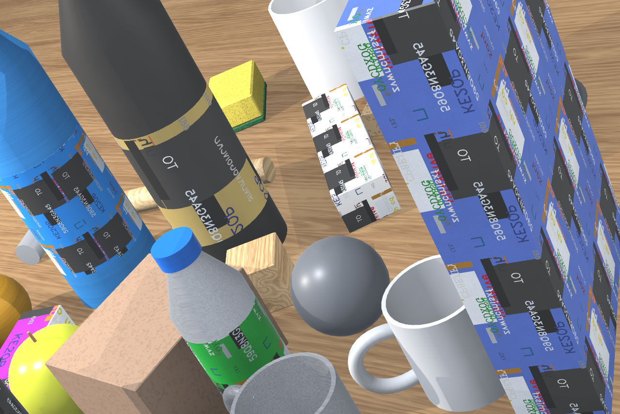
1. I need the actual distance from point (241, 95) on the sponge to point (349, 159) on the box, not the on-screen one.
248 mm
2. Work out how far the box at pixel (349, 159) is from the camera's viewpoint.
912 mm
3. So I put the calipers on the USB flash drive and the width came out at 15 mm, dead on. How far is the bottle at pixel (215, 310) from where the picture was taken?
679 mm
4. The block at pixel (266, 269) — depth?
827 mm
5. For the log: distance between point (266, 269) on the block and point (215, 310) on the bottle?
151 mm
